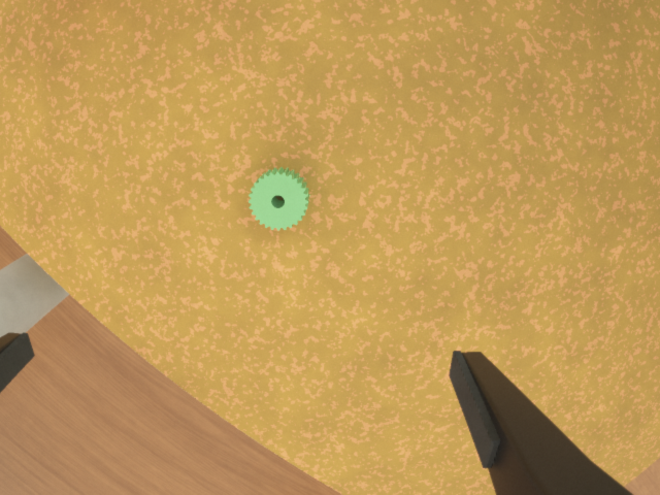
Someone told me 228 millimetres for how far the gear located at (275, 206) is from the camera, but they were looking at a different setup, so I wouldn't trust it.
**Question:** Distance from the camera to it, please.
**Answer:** 277 millimetres.

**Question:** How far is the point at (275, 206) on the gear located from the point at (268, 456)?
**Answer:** The distance is about 1354 millimetres.

